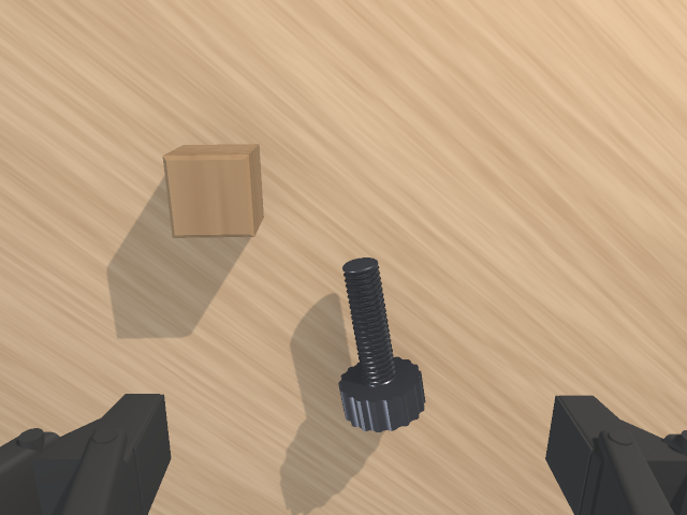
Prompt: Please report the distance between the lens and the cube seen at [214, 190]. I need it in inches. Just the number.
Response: 6.3

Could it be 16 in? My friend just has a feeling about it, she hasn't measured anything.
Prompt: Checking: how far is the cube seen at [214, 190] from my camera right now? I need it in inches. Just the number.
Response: 6.3

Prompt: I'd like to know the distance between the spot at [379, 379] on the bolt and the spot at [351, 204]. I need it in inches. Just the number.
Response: 2.3

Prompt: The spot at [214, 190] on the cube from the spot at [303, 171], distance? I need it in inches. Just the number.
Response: 1.4

